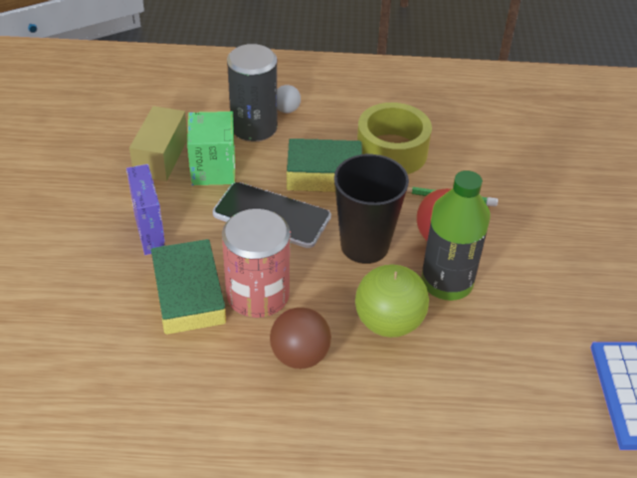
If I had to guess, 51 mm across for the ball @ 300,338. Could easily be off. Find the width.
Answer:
Approx. 64 mm.
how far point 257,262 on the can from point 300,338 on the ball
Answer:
Approx. 93 mm.
